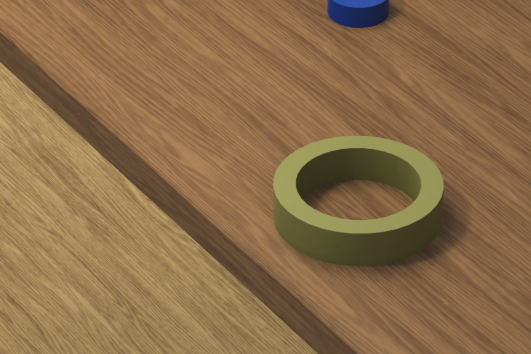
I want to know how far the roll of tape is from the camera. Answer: 1.49 metres
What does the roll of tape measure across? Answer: 0.1 metres
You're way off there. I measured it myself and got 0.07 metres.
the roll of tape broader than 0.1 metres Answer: no
